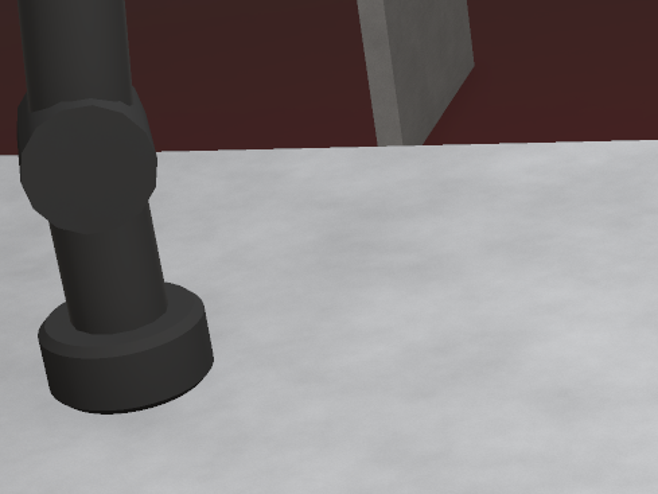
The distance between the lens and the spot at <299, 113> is 370.9 cm.
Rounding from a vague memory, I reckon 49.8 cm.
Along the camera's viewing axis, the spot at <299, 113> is 370.9 cm out.
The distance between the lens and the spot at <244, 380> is 99.7 cm.
